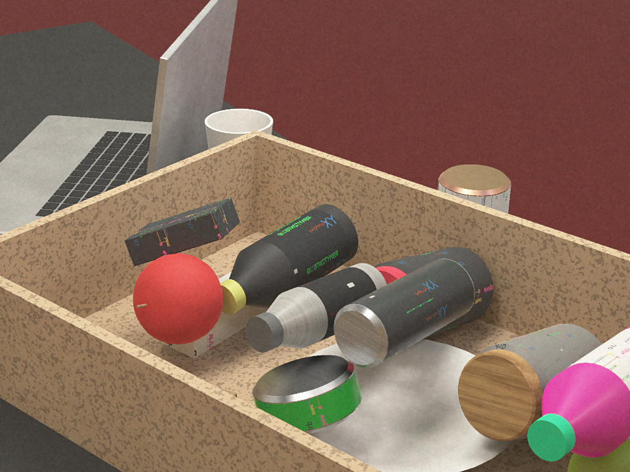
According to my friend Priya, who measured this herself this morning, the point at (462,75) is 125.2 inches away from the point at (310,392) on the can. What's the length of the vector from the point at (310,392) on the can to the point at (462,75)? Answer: 125.2 inches
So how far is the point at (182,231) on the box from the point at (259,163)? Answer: Straight line: 10.4 inches.
